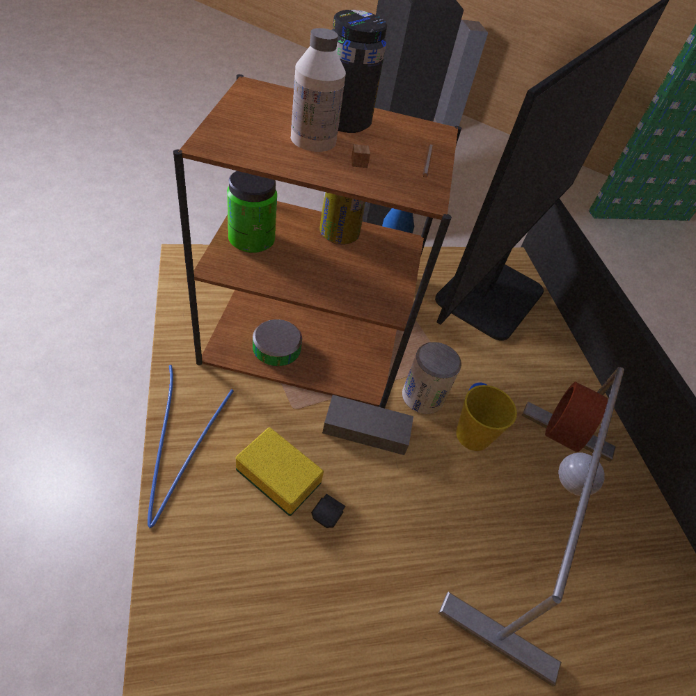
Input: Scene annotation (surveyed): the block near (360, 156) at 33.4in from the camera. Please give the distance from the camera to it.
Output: 33.4in
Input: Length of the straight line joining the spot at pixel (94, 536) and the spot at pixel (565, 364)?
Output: 63.6in
